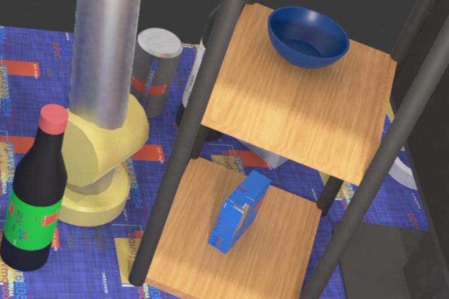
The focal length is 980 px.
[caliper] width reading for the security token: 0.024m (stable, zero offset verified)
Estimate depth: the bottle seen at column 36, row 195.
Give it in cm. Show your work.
Actual span ~ 5.9 cm
Edge pixels: (12, 182), (63, 193)
Span in pixels = sqrt((63 - 12)**2 + (193 - 182)**2) = 52 px
Depth = focal length * actual span / span in pixels = 980 * 5.9 / 52 = 111.2 cm
